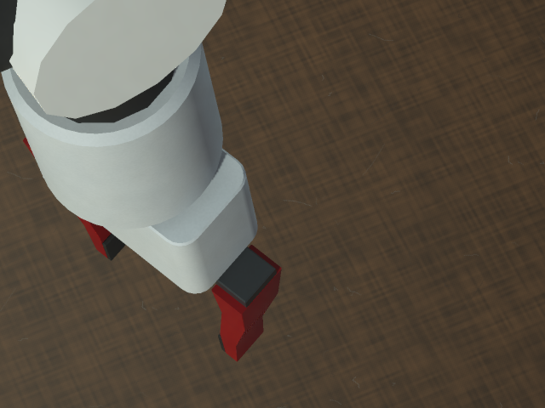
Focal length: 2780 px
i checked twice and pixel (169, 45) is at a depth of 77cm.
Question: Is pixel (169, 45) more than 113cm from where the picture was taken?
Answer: no

